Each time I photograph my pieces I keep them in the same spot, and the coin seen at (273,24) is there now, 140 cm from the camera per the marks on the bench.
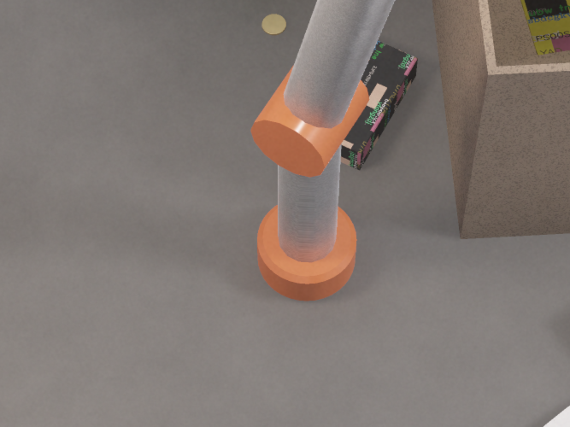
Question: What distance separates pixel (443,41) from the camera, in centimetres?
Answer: 136

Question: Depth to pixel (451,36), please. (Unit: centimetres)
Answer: 131

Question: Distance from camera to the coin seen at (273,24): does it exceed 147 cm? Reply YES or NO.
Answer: NO

